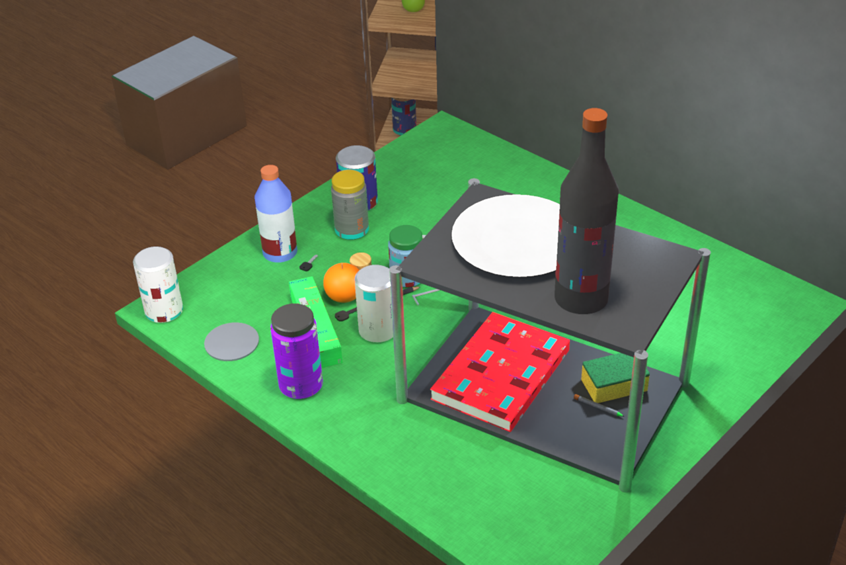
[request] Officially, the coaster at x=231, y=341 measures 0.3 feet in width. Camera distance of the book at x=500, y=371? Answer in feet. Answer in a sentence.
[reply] That's 6.4 feet.
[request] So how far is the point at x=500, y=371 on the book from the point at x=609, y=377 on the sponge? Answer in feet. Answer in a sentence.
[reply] I get 0.6 feet.
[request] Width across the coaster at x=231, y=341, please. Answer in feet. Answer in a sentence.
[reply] No need to estimate: it's 0.3 feet.
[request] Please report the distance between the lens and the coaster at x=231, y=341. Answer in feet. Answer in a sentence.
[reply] The depth is 6.7 feet.
